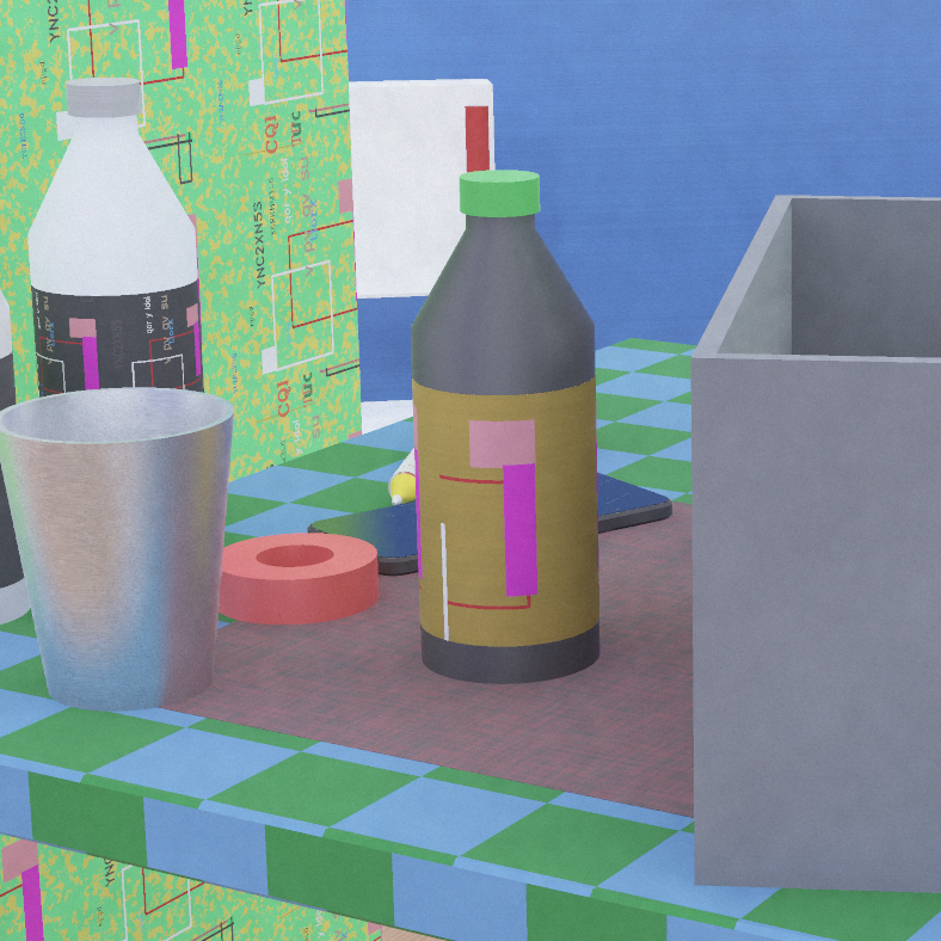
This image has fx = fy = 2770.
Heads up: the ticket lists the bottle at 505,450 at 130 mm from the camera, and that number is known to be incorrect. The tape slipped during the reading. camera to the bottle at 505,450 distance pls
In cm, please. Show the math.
Real span ≈ 6.9 cm
Endpoints: (413, 429), (596, 424)
Span in pixels = √((596 − 413)² + (429 − 424)²) = 183 px
Distance = focal length × real span ÷ span in pixels = 2770 × 6.9 ÷ 183 = 104.4 cm
